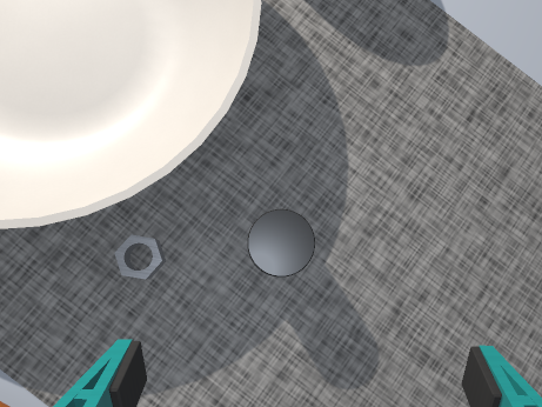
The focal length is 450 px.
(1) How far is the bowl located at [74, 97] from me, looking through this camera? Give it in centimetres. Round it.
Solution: 19 centimetres
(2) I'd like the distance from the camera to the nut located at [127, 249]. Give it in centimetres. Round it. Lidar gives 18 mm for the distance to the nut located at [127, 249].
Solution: Roughly 18 centimetres. The 18 mm figure must have the wrong number or unit.
